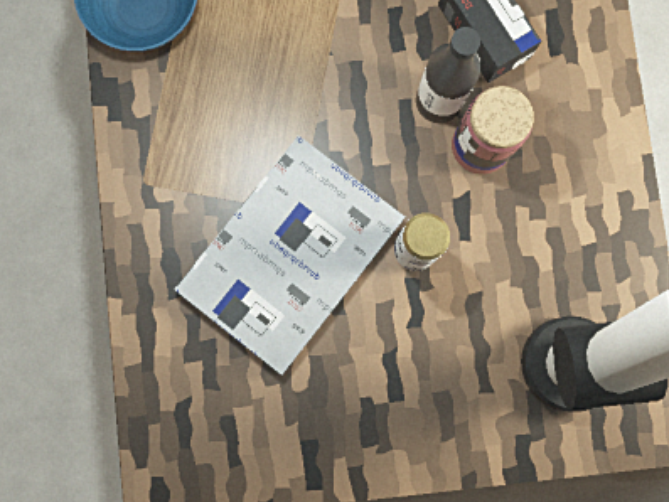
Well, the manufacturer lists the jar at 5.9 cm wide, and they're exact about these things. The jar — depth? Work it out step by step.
Real size ≈ 5.9 cm (your figure)
Endpoints: (469, 107), (514, 152)
Apparent size = √((514 - 469)² + (152 - 107)²) = 64 px
Focal length ≈ 970 px
Distance = focal length × real size / apparent size = 970 × 5.9 / 64 = 89.4 cm
